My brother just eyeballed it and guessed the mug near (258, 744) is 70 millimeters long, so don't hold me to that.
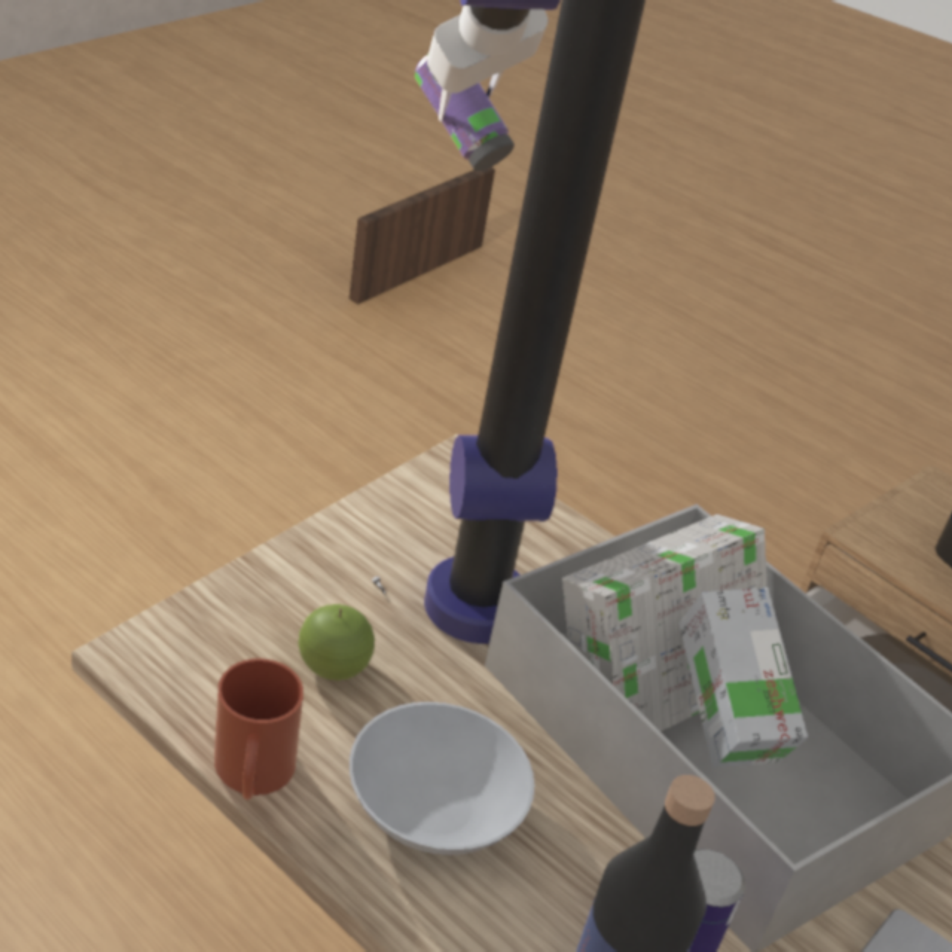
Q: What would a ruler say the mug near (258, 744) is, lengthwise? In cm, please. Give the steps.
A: Depth ~ 131.4 cm
Edges: (254, 795), (262, 660)
Size in pixels = sqrt((262 - 254)**2 + (795 - 660)**2) = 135 px
Focal length ~ 1420 px
Real size = depth * size in pixels / focal length = 131.4 * 135 / 1420 = 12.5 cm
